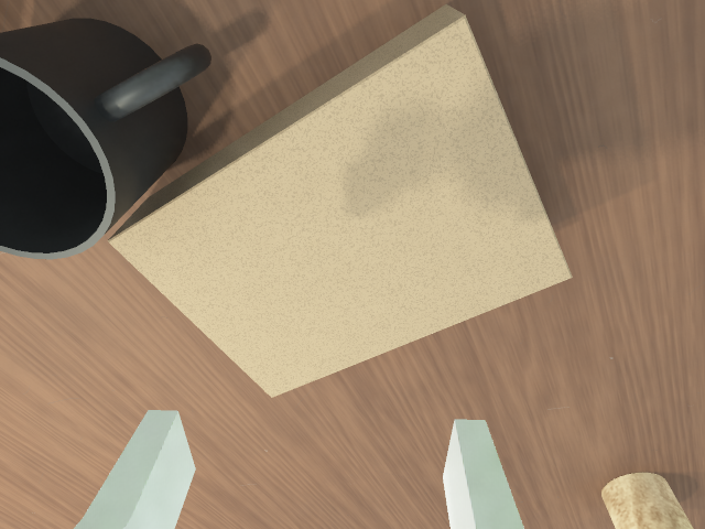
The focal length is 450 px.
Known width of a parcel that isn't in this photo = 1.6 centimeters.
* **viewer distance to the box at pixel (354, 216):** 20.4 centimeters
